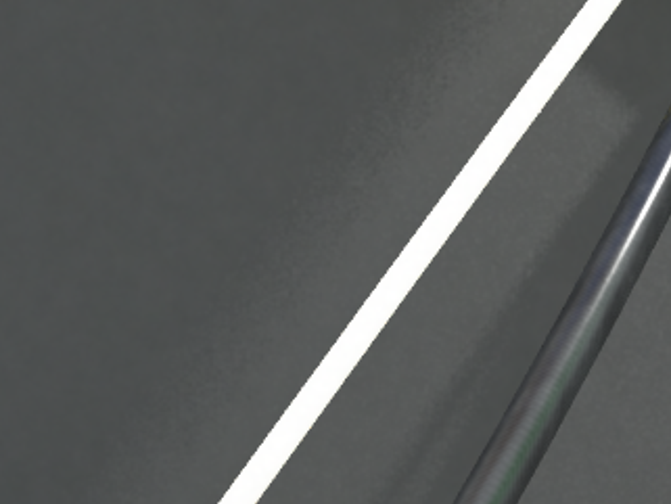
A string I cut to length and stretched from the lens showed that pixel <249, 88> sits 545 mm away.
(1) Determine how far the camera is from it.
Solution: 545 mm
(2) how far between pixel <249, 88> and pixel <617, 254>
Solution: 186 mm
